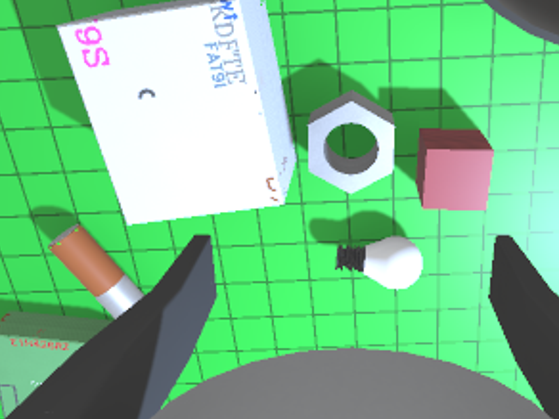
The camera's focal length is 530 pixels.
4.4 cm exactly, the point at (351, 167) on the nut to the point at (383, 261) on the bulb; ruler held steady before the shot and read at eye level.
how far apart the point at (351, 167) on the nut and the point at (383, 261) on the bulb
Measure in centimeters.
4.4 cm
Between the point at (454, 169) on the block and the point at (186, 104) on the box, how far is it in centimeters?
10.3 cm
